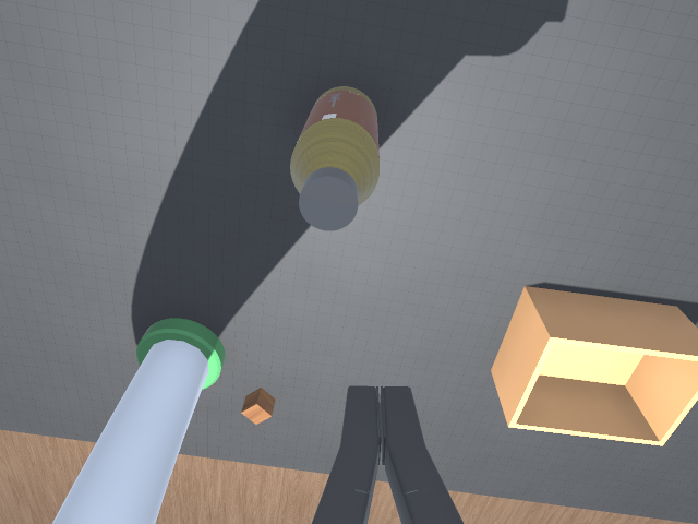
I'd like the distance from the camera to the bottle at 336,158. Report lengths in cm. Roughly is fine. 25 cm
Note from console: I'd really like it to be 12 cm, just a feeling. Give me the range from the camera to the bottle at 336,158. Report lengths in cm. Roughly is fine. 25 cm
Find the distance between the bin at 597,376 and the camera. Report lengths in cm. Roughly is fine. 50 cm
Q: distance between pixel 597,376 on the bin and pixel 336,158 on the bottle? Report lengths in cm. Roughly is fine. 41 cm
